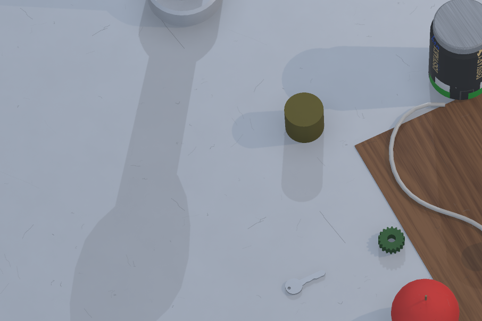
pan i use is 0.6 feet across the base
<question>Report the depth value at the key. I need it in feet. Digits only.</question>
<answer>9.5</answer>
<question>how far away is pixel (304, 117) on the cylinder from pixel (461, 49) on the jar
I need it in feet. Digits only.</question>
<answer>0.7</answer>
